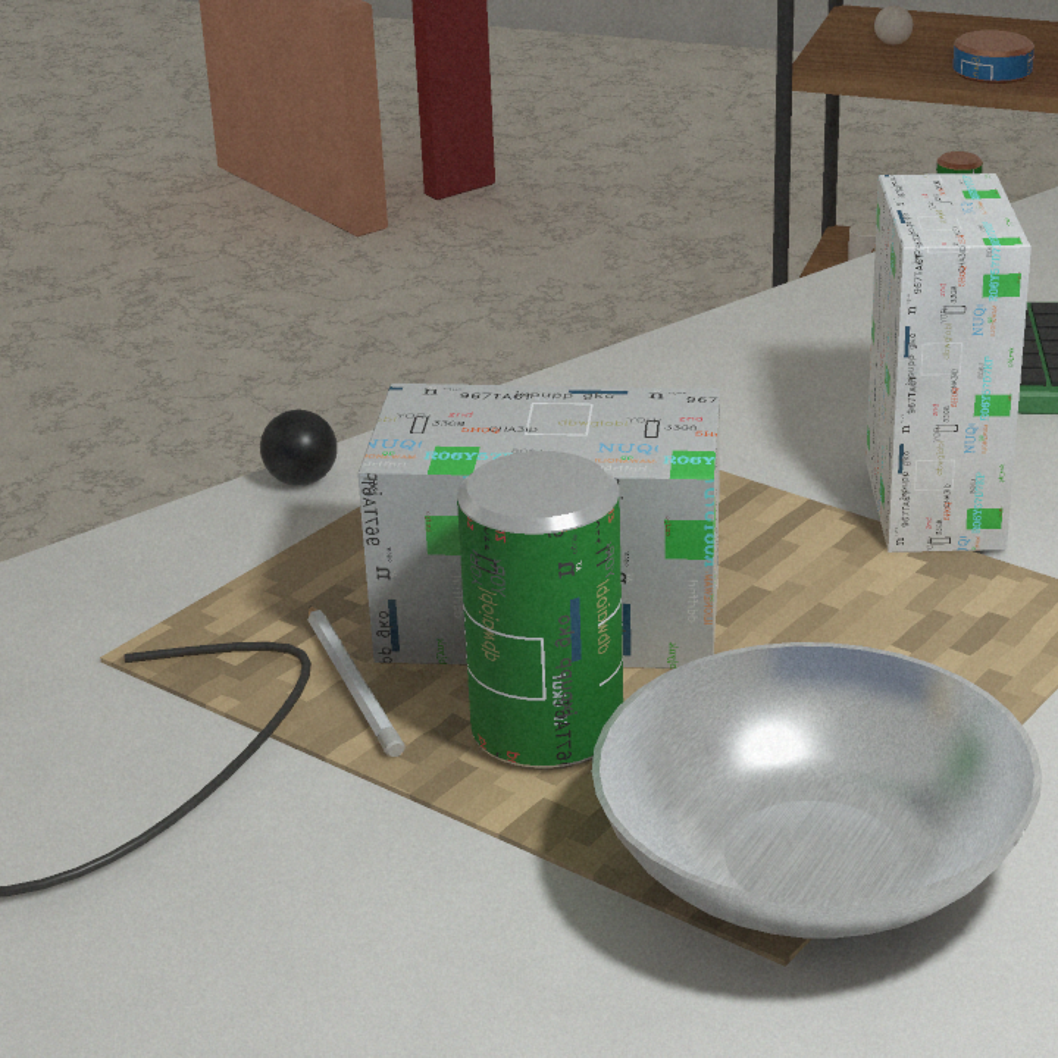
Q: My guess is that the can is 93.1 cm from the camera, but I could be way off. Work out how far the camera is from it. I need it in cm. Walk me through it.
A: Physical size ≈ 6.4 cm
Edges: (465, 612), (621, 608)
Apparent size = √((621 - 465)² + (612 - 608)²) = 156 px
Focal length ≈ 2190 px
Depth = focal length × physical size / apparent size = 2190 × 6.4 / 156 = 89.8 cm
